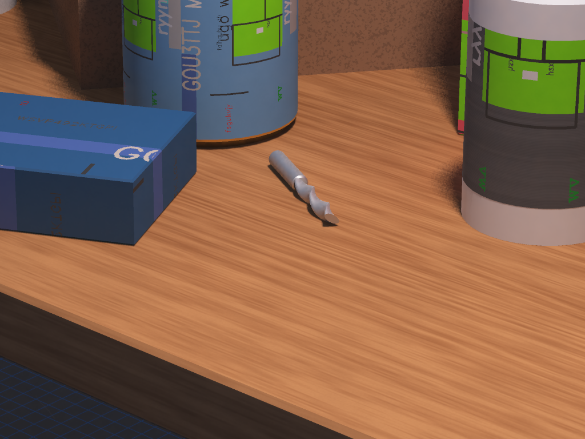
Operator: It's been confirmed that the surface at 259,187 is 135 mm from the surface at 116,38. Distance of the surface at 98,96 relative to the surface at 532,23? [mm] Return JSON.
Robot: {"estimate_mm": 249}
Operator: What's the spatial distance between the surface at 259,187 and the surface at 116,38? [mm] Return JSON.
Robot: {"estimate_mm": 135}
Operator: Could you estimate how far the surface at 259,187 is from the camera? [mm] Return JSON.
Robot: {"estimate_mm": 902}
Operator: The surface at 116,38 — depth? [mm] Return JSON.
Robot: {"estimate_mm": 1000}
